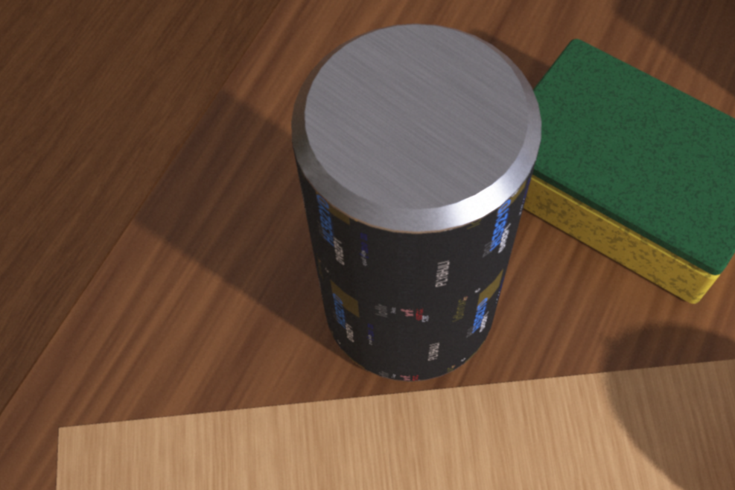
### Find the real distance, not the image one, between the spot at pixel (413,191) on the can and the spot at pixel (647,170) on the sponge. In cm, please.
14.3 centimetres

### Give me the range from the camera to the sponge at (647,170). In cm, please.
31.7 centimetres

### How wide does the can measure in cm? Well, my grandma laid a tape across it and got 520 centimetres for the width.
Roughly 6.4 centimetres. The 520 centimetres figure must have the wrong number or unit.

